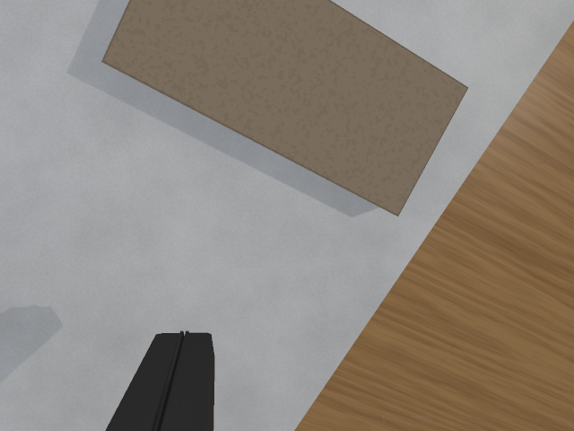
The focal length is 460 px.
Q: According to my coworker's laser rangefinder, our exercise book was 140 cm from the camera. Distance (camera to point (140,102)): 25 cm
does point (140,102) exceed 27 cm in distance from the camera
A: no
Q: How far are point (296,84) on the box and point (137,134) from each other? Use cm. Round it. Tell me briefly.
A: I get 9 cm.
